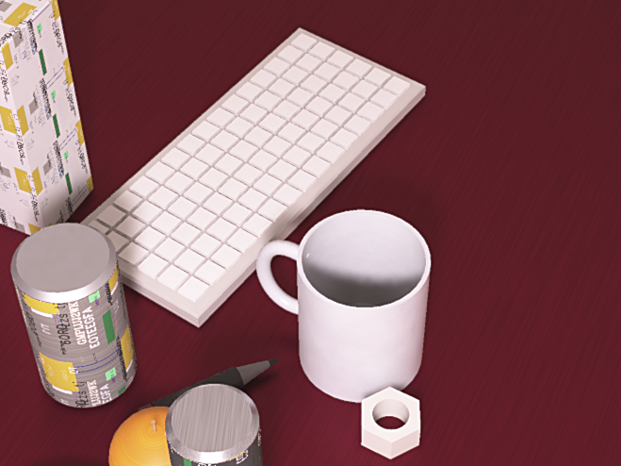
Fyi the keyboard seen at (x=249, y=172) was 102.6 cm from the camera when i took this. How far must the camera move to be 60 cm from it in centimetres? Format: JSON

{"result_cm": 42.6}

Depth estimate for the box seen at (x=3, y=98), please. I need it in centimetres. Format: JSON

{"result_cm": 89.8}

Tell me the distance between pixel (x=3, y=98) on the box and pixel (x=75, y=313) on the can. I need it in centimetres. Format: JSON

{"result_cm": 17.1}

